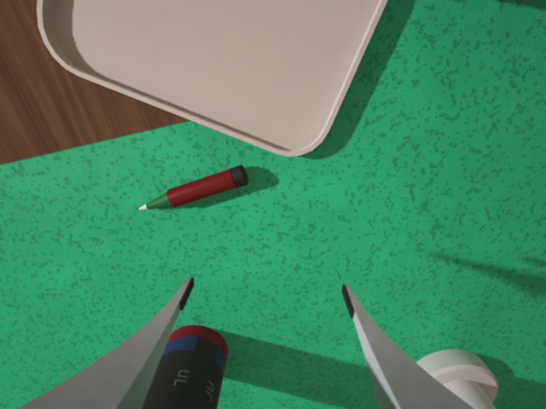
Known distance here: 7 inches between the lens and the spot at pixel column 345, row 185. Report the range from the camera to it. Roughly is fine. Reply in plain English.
The depth is 7 inches.

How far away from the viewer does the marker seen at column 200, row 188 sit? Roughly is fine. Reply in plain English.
7 inches.

